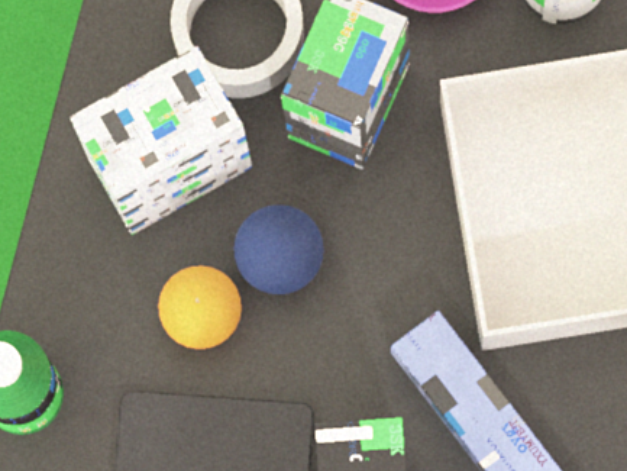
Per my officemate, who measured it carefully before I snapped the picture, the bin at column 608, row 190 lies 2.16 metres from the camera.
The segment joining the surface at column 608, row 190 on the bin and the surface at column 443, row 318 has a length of 0.12 metres.
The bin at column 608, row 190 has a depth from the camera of 2.16 metres.
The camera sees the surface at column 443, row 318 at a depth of 2.12 metres.
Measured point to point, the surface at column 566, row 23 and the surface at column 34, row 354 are 0.36 metres apart.
